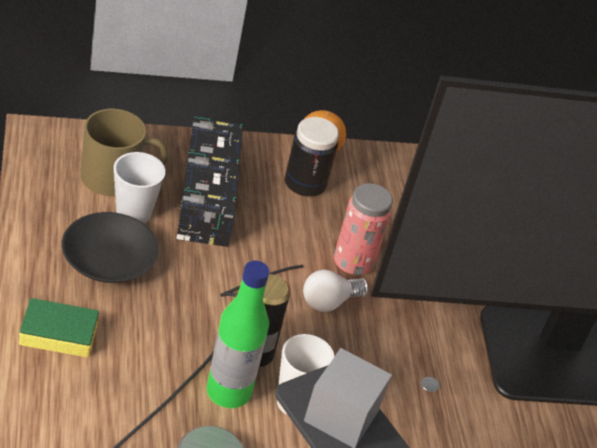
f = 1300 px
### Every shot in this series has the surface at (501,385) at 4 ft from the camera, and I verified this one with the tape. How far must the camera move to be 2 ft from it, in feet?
2 ft

